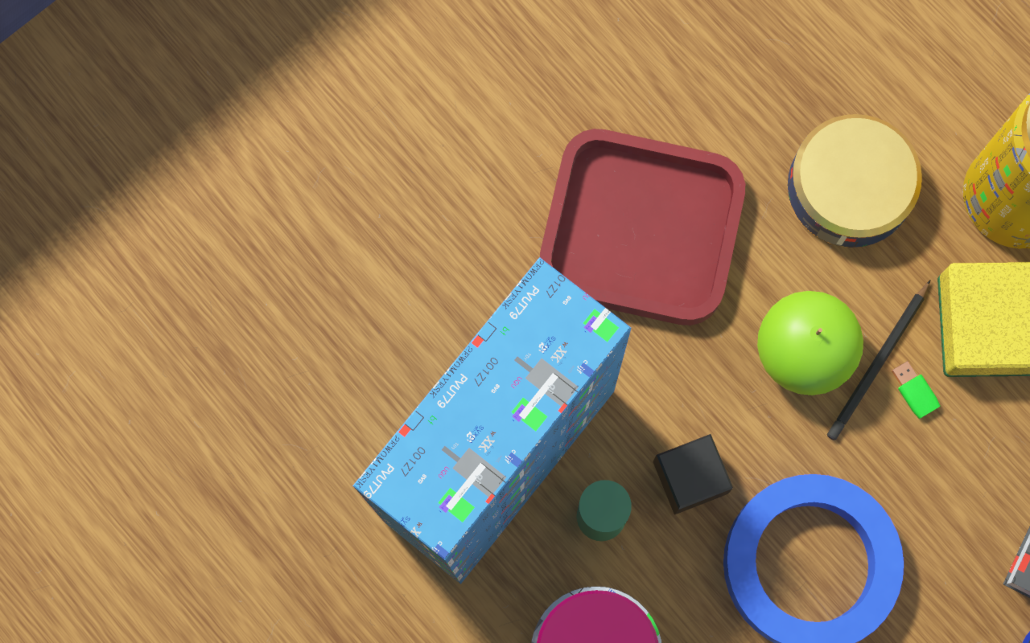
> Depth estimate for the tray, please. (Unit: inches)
46.9 inches
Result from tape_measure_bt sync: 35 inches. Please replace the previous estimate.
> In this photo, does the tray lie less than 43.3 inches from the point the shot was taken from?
Yes
